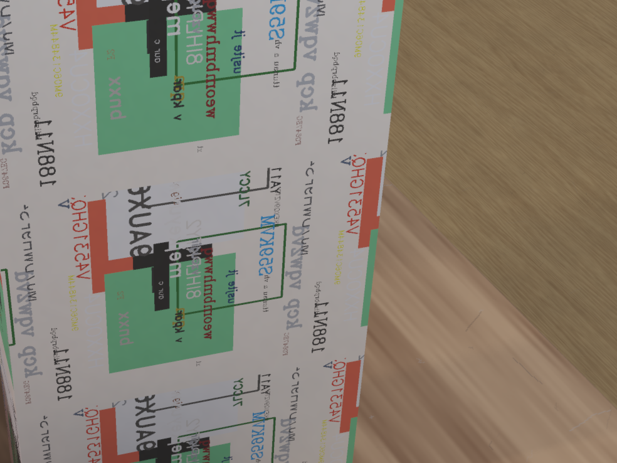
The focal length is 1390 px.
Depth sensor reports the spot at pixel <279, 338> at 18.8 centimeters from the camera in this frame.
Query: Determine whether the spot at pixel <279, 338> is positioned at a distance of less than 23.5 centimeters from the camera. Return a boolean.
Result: true
